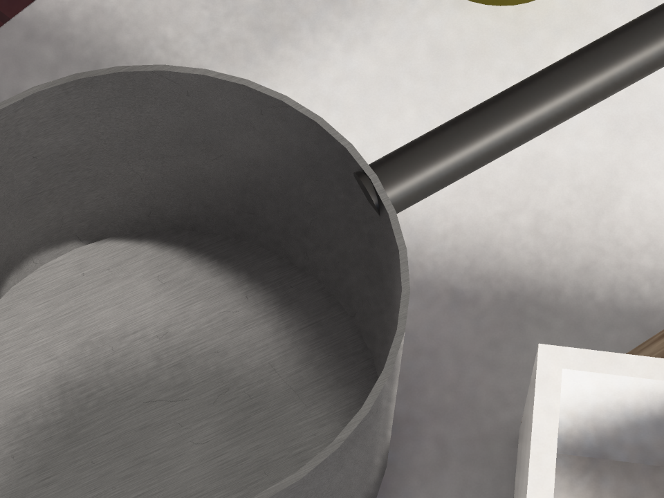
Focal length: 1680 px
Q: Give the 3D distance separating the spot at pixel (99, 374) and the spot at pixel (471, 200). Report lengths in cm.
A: 18.8 centimeters
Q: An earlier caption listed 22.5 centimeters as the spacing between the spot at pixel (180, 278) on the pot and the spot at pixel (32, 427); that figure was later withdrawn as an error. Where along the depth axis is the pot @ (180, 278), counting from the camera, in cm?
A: 74.2 centimeters
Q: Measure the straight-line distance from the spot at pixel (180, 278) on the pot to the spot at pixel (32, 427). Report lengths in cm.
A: 9.4 centimeters
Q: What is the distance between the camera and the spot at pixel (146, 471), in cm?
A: 69.2 centimeters
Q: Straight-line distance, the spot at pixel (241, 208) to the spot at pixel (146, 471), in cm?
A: 12.2 centimeters
